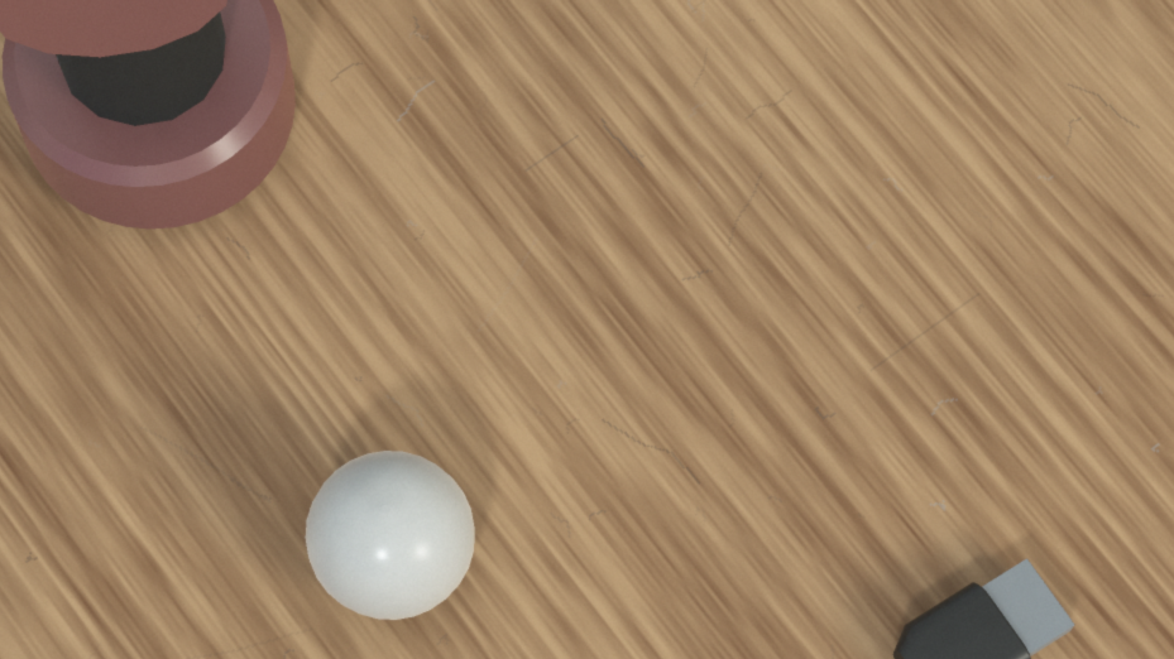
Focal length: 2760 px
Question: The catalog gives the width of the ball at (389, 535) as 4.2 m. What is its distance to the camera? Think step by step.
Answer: 4.2 m can't be right, so I'll go by the picture.
Physical size ≈ 4.2 cm
Endpoints: (306, 535), (474, 535)
Size in pixels = 474 - 306 = 168 px
Distance from the camera = focal length · physical size / size in pixels = 2760 · 4.2 / 168 = 69.0 cm
